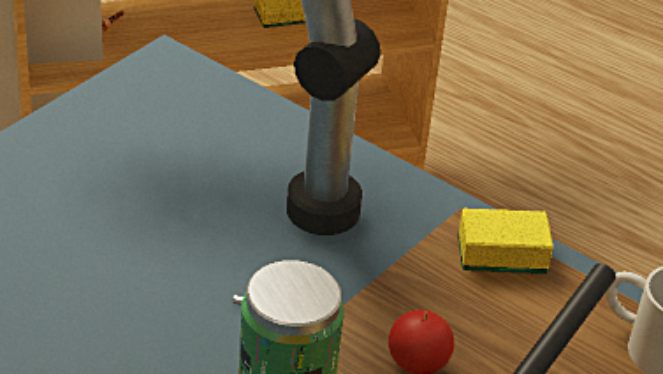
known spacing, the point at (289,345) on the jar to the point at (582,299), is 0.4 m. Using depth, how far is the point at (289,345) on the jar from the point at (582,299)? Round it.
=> 0.4 m
